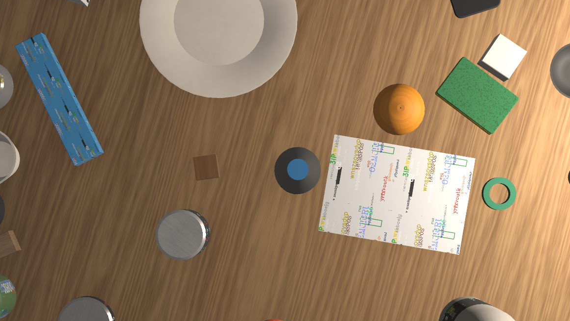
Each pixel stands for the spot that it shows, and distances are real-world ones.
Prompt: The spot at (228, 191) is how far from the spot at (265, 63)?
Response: 0.21m or so.

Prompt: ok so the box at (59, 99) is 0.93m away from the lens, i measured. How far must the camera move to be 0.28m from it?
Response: Going by the figure you gave, it's 0.65m.

